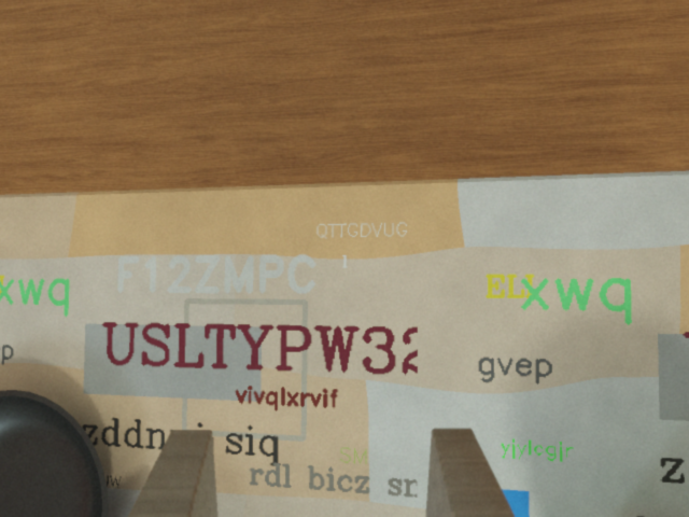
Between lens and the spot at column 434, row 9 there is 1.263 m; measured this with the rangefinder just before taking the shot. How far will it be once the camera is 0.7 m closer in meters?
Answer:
0.563 m
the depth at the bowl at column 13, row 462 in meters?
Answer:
0.373 m
